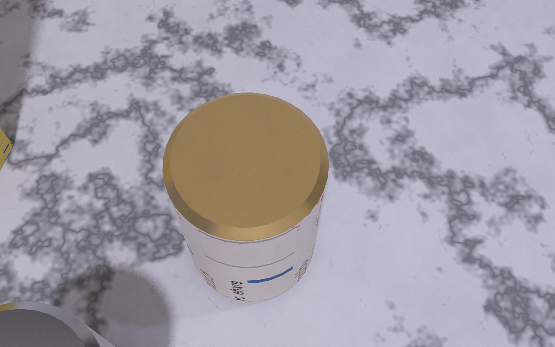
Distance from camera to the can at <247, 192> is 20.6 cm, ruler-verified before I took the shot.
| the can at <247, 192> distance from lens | 20.6 cm |
